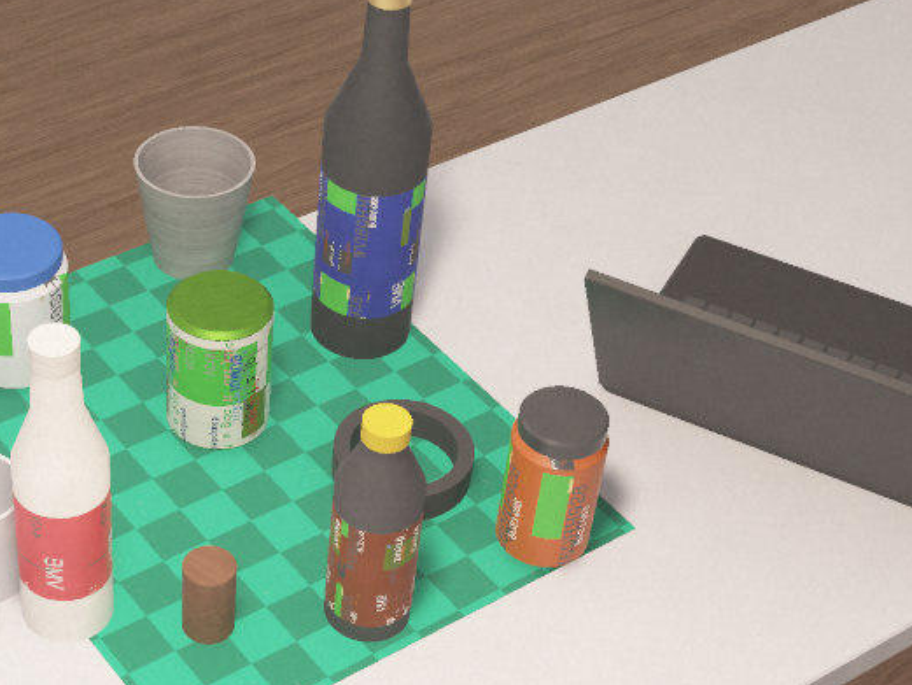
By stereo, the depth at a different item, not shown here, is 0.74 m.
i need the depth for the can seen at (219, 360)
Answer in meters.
about 1.35m

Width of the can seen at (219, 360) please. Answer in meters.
about 0.07m

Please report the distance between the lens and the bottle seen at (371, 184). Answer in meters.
about 1.37m

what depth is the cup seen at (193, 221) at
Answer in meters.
about 1.49m

